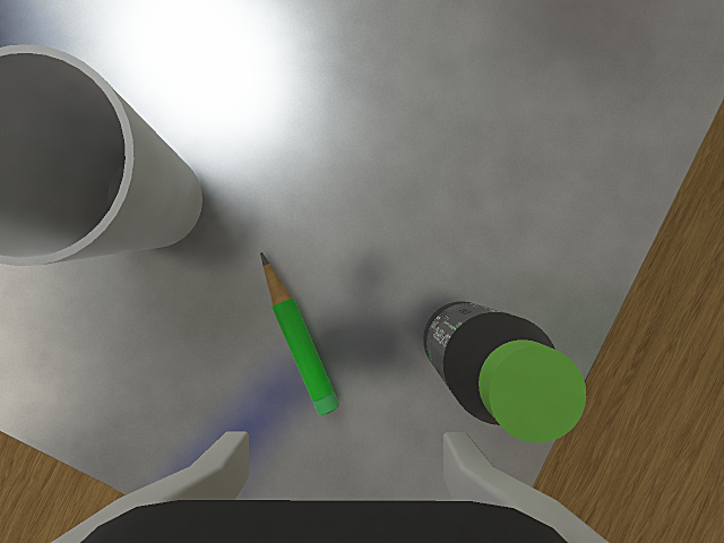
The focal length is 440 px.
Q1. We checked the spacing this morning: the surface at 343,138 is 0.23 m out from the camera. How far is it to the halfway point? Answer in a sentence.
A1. It works out to 0.115 m.

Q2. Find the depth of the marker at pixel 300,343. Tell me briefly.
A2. 0.218 m from the camera.

